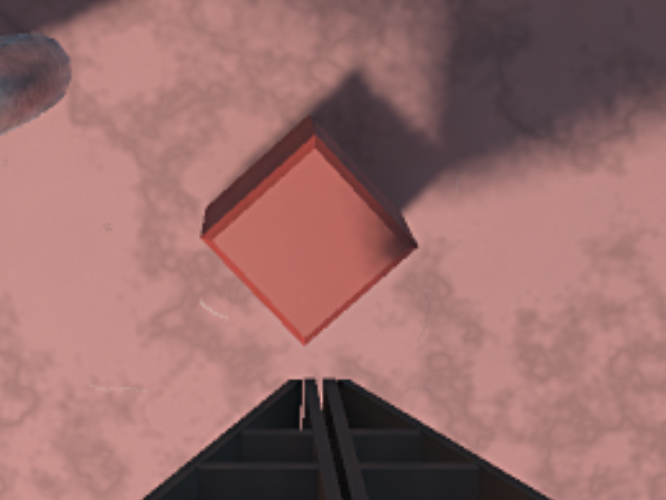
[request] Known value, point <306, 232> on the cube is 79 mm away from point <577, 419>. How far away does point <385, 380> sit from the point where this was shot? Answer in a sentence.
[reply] The camera sees point <385, 380> at a depth of 253 mm.
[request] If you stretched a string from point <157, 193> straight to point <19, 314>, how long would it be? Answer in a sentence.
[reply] As the crow flies, point <157, 193> to point <19, 314> is 38 mm.
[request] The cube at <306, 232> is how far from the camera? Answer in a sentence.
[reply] Relative to the camera, the cube at <306, 232> sits at a depth of 215 mm.
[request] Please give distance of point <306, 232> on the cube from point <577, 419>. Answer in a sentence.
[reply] Taking depth into account, point <306, 232> on the cube and point <577, 419> are 79 mm apart.
